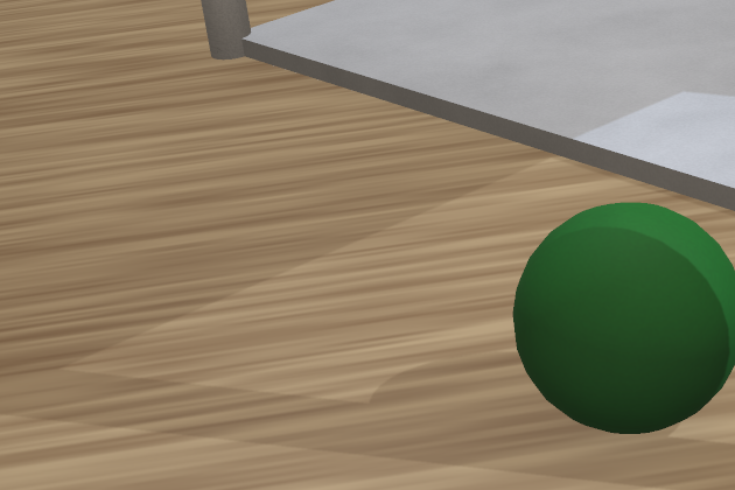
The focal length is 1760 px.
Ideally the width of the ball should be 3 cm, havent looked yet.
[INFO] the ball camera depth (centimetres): 30.5
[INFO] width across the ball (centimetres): 4.1
